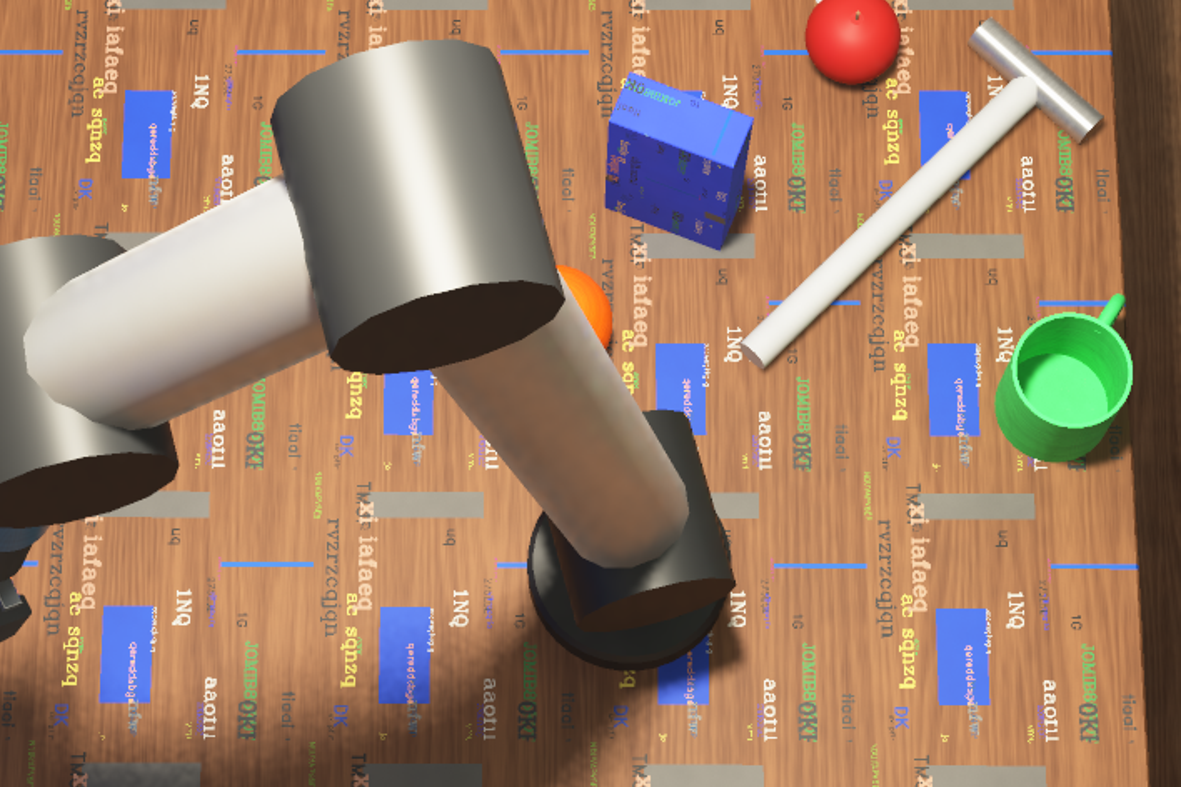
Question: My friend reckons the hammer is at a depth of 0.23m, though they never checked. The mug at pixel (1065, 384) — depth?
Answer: 2.25m

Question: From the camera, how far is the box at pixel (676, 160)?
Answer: 2.16m

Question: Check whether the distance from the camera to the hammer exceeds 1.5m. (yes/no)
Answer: yes

